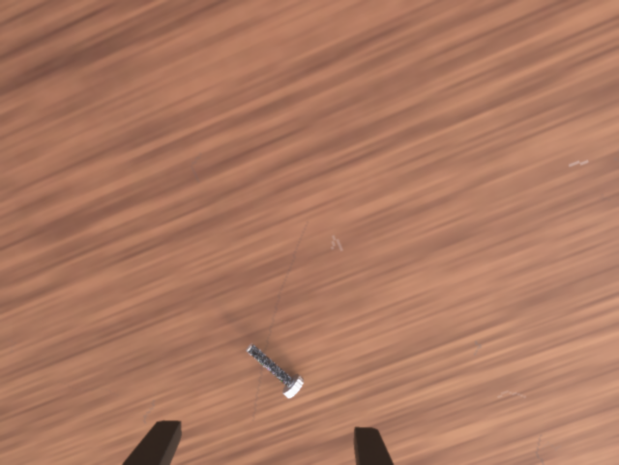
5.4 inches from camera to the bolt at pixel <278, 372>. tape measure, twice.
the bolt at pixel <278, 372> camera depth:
5.4 inches.
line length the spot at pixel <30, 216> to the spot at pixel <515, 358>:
5.7 inches.
